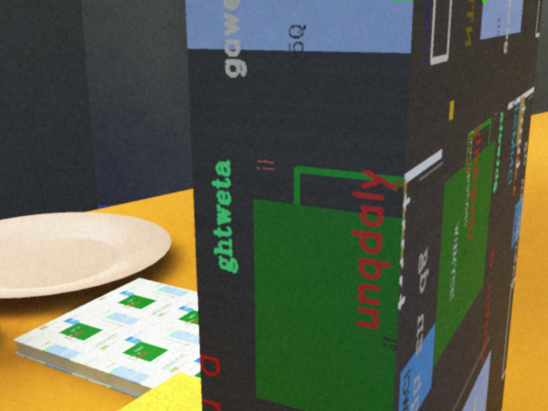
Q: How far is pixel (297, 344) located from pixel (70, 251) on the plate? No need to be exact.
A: Straight line: 22 in.
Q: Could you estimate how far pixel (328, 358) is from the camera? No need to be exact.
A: It's 7 in away.
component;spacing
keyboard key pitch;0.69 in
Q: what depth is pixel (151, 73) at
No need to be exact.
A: 120 in, roughly.
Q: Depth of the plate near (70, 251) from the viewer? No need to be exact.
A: Approximately 28 in.
